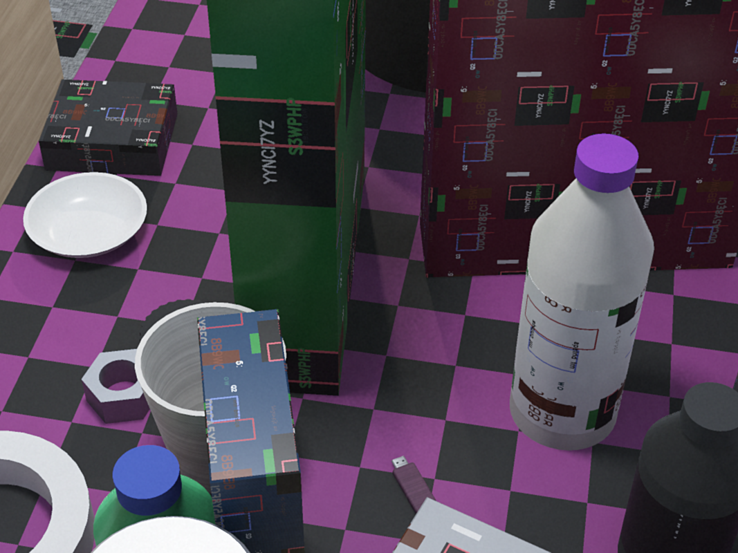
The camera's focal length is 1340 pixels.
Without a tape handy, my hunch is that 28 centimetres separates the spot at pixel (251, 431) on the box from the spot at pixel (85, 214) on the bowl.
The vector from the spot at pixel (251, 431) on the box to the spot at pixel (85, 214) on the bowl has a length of 38.8 centimetres.
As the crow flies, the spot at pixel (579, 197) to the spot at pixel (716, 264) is 24.6 centimetres.
